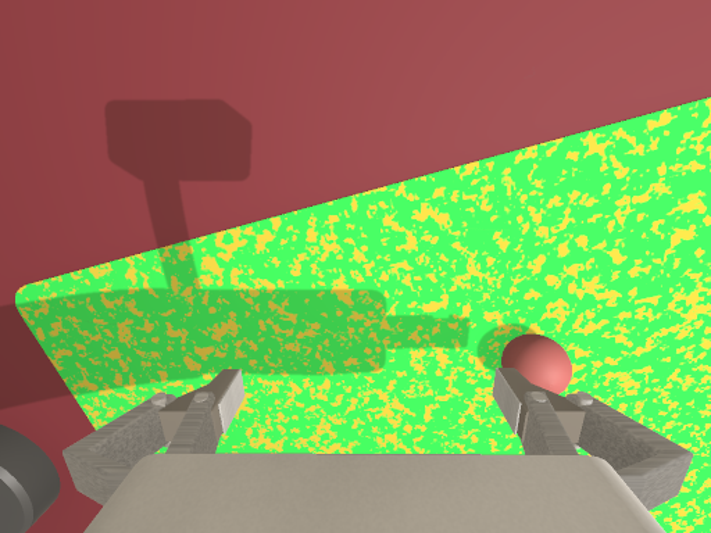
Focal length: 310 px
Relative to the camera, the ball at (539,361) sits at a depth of 14.2 cm.
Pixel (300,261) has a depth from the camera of 16.1 cm.
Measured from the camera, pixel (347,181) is 14.9 cm away.
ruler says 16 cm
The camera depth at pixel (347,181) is 16 cm.
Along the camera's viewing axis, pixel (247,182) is 16.3 cm out.
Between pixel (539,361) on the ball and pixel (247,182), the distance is 17.1 cm.
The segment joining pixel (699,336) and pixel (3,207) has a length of 39.2 cm.
